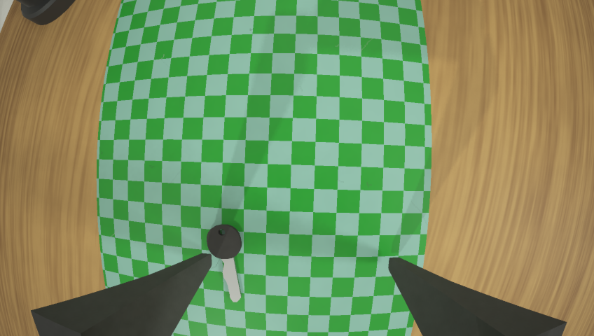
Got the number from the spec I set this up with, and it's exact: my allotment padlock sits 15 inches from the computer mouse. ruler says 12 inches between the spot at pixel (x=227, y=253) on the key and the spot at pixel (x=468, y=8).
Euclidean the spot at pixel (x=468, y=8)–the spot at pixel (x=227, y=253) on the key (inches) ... 12
